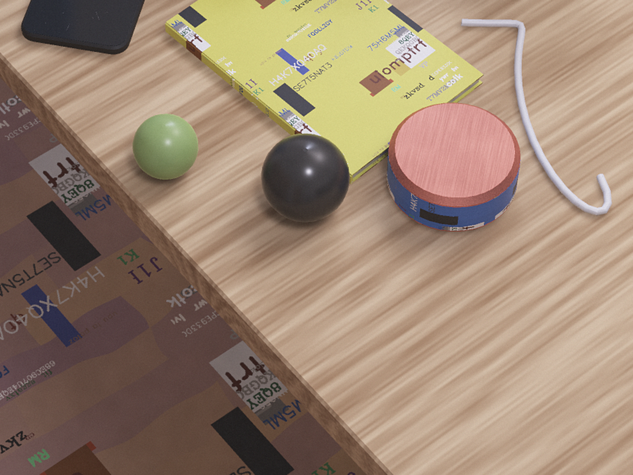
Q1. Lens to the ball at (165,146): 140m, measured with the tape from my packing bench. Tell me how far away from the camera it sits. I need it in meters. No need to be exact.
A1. Roughly 1.3m. The 140m figure must have the wrong number or unit.

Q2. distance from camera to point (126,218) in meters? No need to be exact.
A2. around 2.2m

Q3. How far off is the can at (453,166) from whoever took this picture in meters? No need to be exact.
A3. around 1.3m

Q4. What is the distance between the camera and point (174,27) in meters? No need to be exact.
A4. around 1.4m

